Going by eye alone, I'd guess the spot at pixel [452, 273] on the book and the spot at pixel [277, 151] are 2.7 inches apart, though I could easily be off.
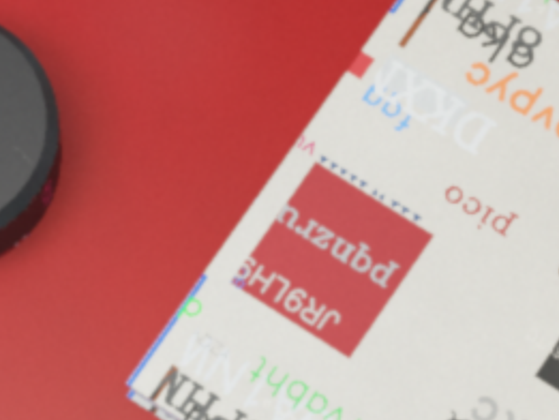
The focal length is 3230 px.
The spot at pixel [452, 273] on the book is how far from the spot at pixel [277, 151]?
roughly 3 inches

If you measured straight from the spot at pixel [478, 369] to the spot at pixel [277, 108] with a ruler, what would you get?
roughly 4.6 inches

